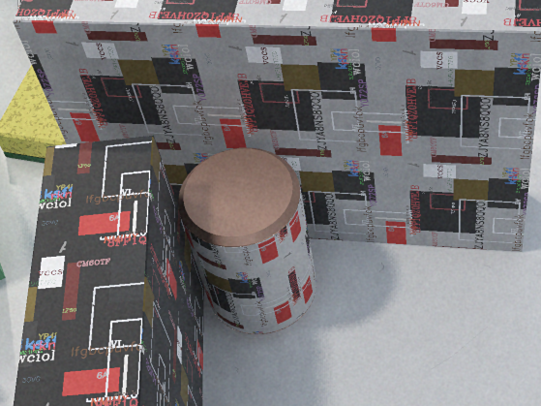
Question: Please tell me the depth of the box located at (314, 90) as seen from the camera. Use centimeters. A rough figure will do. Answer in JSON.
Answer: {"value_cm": 62}

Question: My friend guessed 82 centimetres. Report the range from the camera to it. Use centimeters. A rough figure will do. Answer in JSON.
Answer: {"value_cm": 62}

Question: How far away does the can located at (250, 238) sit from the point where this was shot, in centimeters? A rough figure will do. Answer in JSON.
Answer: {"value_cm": 62}

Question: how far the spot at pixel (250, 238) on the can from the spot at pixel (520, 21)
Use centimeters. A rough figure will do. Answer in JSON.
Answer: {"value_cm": 19}

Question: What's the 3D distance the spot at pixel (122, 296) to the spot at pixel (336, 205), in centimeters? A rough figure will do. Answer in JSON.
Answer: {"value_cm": 21}

